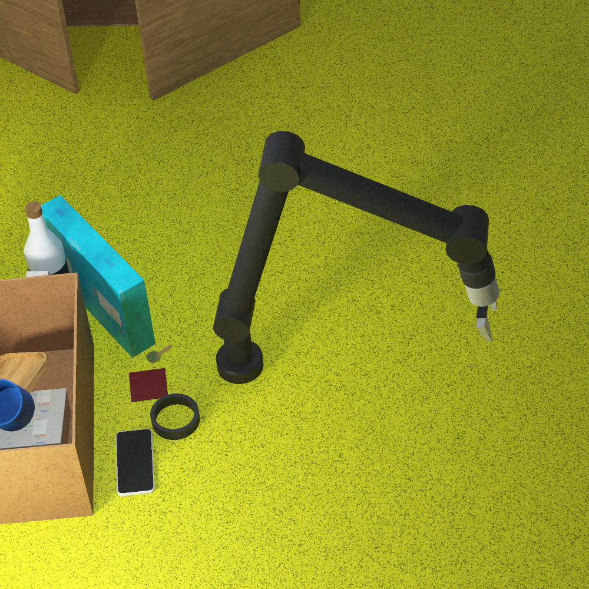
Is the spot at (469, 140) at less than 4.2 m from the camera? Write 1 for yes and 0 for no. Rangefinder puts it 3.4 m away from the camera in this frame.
1
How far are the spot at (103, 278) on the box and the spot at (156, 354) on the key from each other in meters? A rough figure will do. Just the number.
0.2
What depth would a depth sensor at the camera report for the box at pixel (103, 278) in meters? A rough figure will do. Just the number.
2.9
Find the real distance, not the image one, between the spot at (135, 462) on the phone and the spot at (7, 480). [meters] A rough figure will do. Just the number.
0.3
